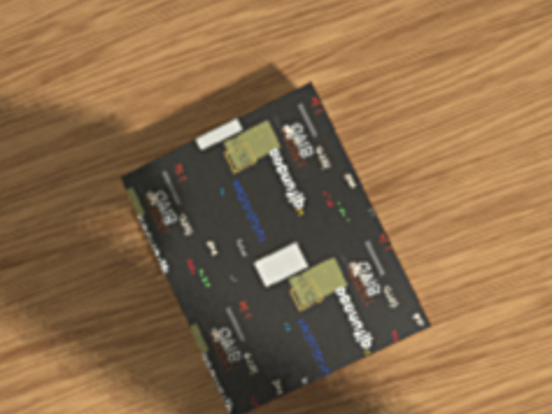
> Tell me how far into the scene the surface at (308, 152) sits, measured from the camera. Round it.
The camera is 0.28 metres from the surface at (308, 152).
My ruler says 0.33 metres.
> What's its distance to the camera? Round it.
According to the information above, 0.33 metres.
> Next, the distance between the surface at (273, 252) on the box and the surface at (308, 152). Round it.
It comes to 0.06 metres.
